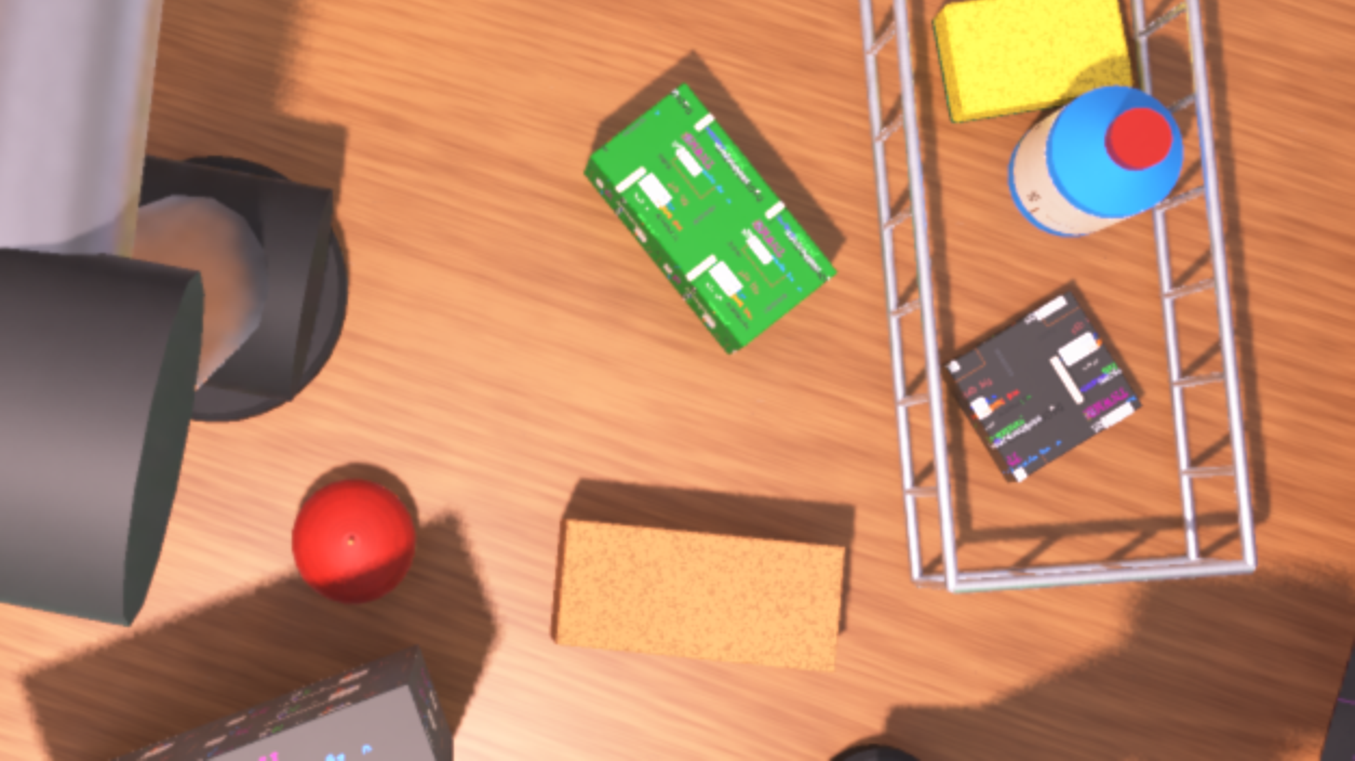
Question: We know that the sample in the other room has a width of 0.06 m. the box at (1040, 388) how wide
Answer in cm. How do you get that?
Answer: Distance from the camera ≈ 130.8 cm
Edge pixels: (974, 426), (1105, 347)
Size in the image = √((1105 − 974)² + (426 − 347)²) = 153 px
Focal length ≈ 2440 px
Physical size = distance from the camera × size in the image / focal length = 130.8 × 153 / 2440 = 8.2 cm
